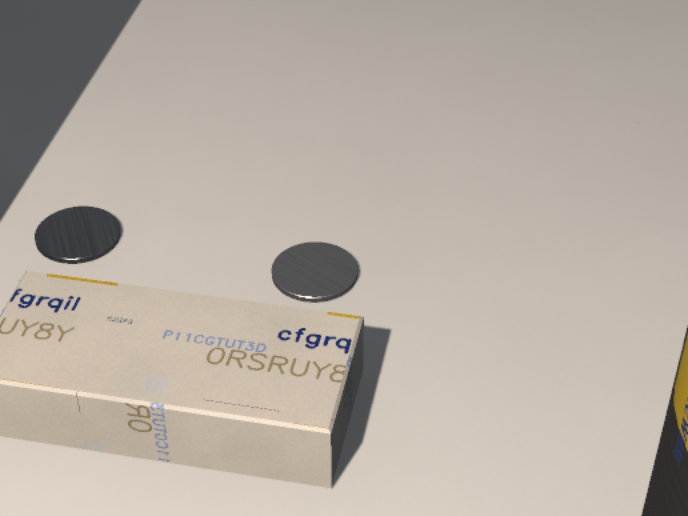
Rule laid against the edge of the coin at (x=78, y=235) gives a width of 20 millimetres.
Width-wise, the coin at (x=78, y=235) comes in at 20 millimetres.
